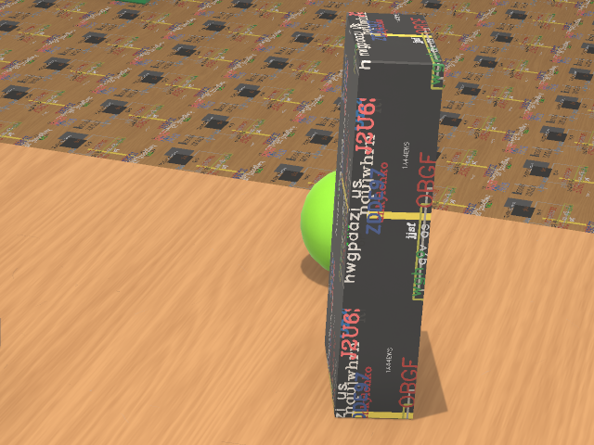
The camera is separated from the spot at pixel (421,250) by 80.8 centimeters.
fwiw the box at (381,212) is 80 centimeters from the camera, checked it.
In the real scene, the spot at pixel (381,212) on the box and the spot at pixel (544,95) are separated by 260.1 centimeters, point to point.
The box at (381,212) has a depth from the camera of 80 centimeters.
